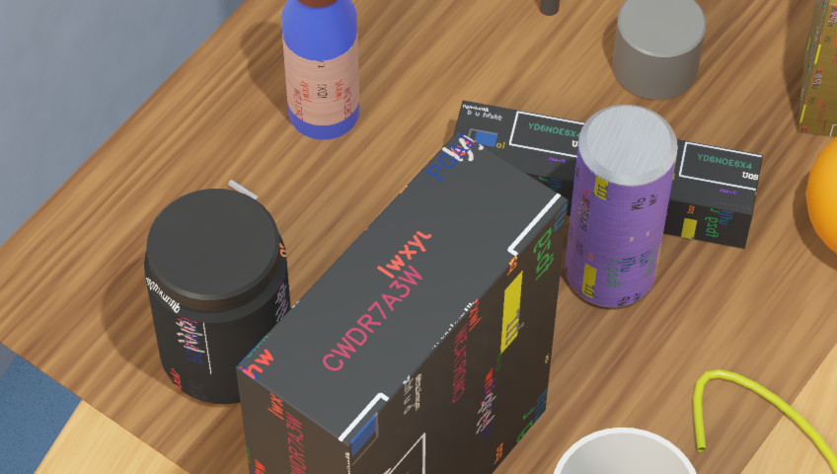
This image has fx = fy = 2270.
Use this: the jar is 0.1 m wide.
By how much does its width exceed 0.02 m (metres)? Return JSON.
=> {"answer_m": 0.08}
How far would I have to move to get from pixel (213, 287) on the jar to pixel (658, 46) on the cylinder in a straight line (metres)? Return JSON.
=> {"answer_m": 0.452}
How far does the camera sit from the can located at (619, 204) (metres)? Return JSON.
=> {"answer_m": 1.641}
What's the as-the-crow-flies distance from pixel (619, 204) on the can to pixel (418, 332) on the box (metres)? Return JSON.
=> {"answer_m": 0.277}
